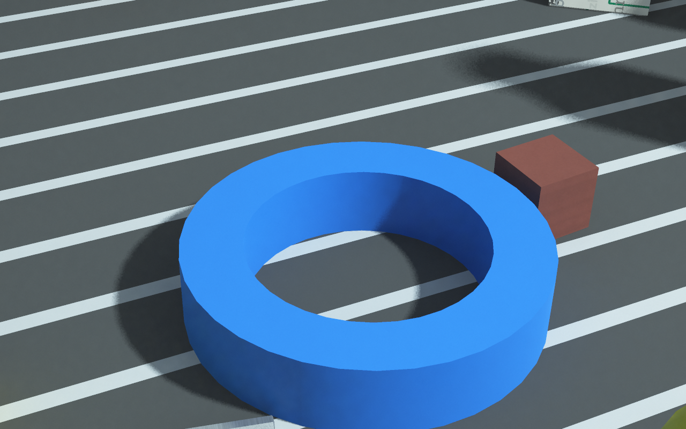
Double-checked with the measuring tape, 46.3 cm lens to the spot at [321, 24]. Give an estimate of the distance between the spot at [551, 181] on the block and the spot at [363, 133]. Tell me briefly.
Straight line: 8.6 cm.

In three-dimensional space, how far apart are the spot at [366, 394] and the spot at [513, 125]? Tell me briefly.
It comes to 16.1 cm.

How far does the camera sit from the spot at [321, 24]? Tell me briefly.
Based on your figure, 46.3 cm.

